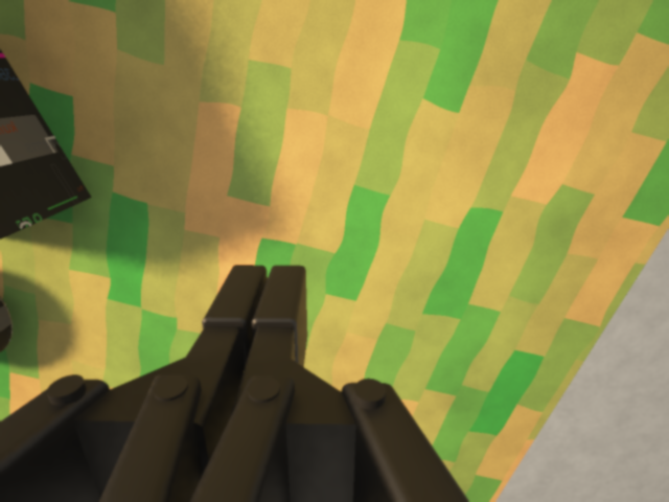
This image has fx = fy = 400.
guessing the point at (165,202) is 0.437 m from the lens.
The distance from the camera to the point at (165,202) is 0.258 m.
